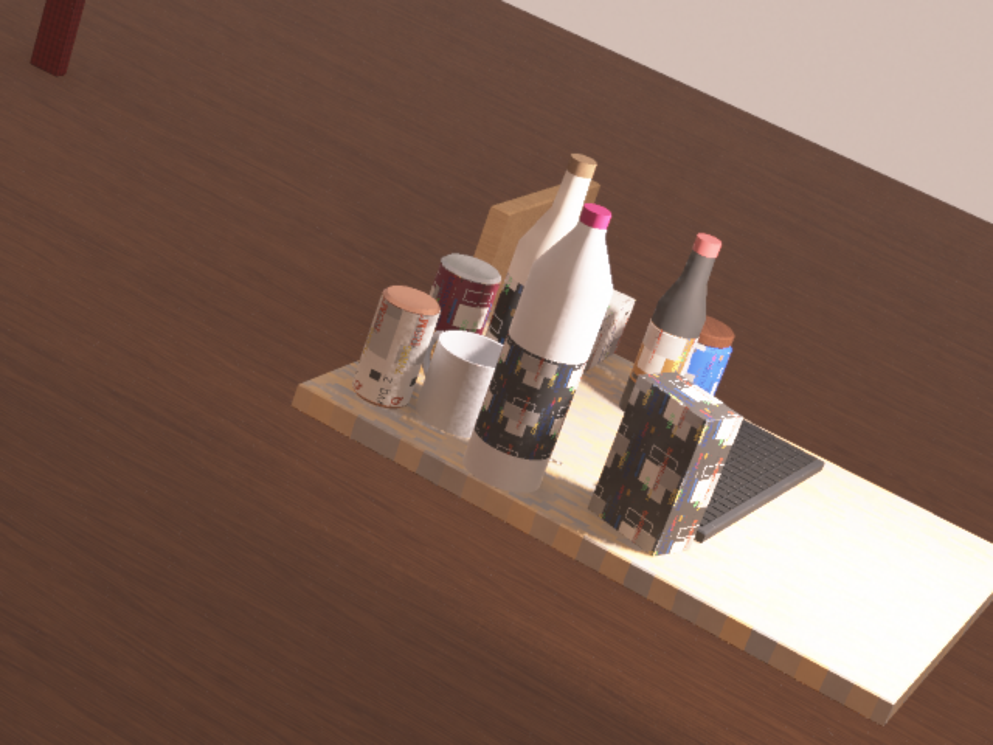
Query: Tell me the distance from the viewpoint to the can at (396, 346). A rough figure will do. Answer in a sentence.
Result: The can at (396, 346) sits 8 feet from the camera.
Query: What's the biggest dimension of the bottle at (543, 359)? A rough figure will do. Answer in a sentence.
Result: The longest visible dimension of the bottle at (543, 359) is 1 foot.
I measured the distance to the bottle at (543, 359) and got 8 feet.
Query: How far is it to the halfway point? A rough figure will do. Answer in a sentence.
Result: That comes to 4 feet.
